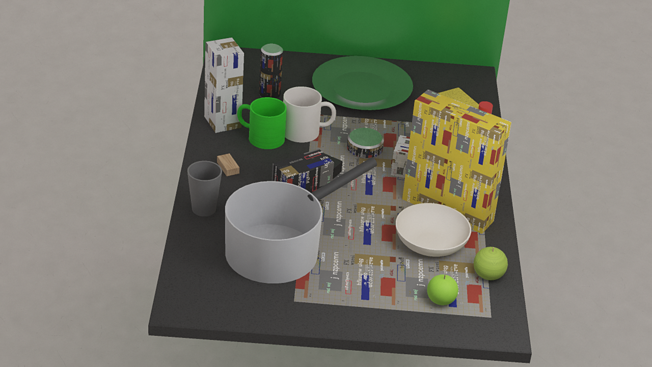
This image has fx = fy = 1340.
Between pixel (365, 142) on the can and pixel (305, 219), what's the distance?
Looks like 0.34 m.
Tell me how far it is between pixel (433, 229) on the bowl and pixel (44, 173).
1.73 m or so.
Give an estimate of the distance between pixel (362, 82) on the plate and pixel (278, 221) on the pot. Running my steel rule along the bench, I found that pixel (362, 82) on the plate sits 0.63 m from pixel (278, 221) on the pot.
From what you told me, 0.63 m.
